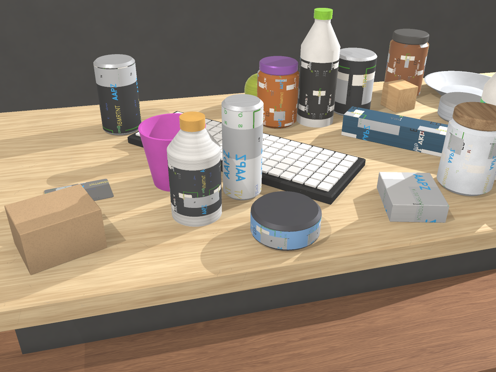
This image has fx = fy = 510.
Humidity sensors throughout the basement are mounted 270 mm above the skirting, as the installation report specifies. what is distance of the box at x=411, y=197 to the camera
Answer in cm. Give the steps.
Actual span ≈ 8.0 cm
Opposite edges: (380, 196), (443, 197)
Apparent span = sqrt((443 - 380)^2 + (197 - 196)^2) = 63 px
Distance from the camera = focal length * actual span / apparent span = 510 * 8.0 / 63 = 64.8 cm
